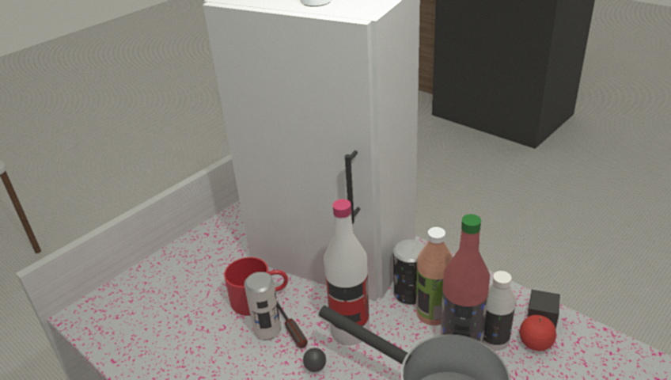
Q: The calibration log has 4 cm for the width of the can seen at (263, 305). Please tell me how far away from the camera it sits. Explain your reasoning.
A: True span ≈ 4.0 cm (given)
Opposite edges: (249, 308), (277, 303)
Span in pixels = √((277 − 249)² + (308 − 303)²) = 28 px
Focal length ≈ 600 px
Depth = focal length × true span ÷ span in pixels = 600 × 4.0 ÷ 28 = 85.7 cm
